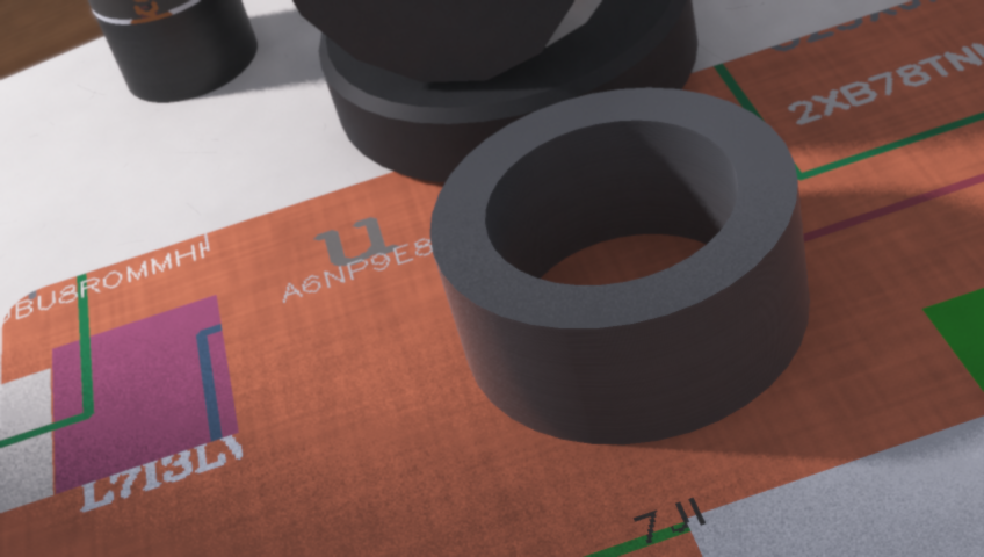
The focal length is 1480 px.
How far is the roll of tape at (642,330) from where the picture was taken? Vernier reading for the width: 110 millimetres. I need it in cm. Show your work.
Actual size = 11.0 cm (from the question)
Opposite edges: (447, 296), (803, 237)
Apparent size = sqrt((803 - 447)**2 + (296 - 237)**2) = 361 px
Distance = focal length * actual size / apparent size = 1480 * 11.0 / 361 = 45.1 cm
